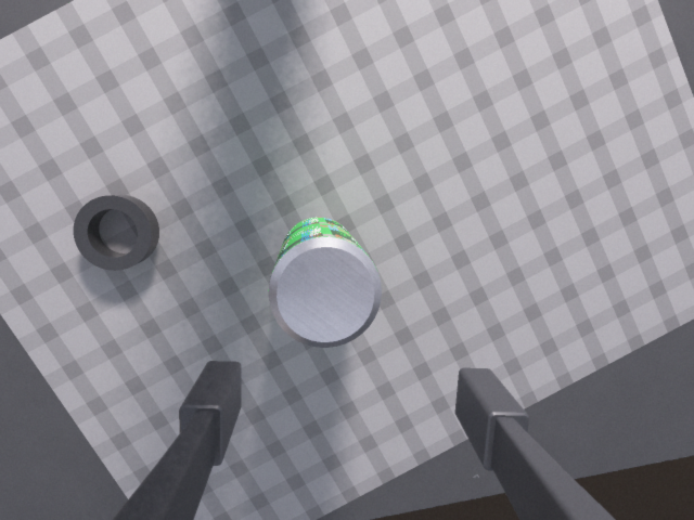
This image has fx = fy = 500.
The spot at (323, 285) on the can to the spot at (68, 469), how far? 282 mm.
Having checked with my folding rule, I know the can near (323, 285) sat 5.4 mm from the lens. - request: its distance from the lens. I think there's been a mix-up: it looks like 229 mm, not 5.4 mm.
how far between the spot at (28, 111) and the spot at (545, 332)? 399 mm.
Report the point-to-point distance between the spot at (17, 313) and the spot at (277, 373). 186 mm.
